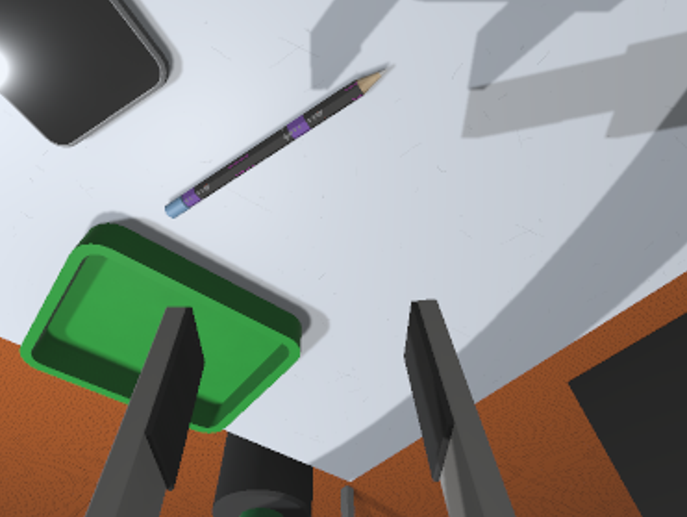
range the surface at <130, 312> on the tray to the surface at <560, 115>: 269 millimeters.
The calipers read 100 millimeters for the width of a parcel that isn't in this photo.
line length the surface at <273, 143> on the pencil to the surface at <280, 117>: 13 millimeters.
